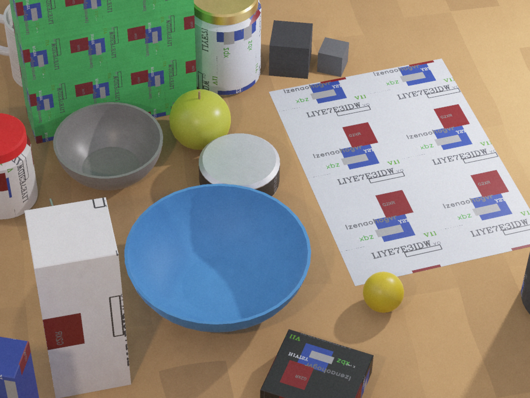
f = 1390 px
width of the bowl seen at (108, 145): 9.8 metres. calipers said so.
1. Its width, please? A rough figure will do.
9.8 metres can't be right. It looks like about 0.1 metres.
